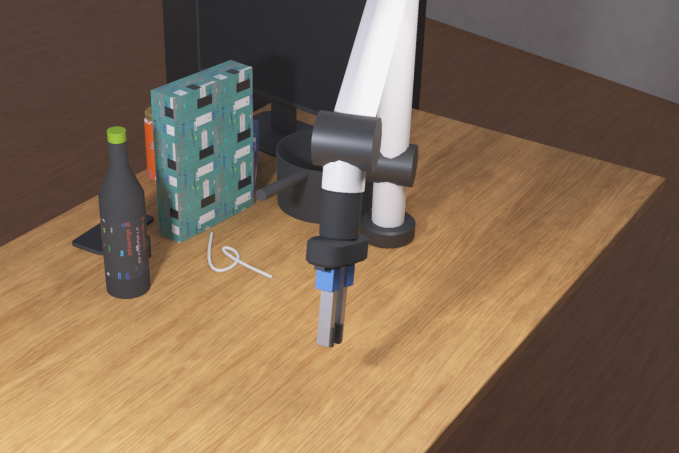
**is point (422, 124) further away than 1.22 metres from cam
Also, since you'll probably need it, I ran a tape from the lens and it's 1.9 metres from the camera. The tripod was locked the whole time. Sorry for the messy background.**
Yes

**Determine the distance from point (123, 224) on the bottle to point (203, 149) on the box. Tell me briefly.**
Straight line: 0.2 metres.

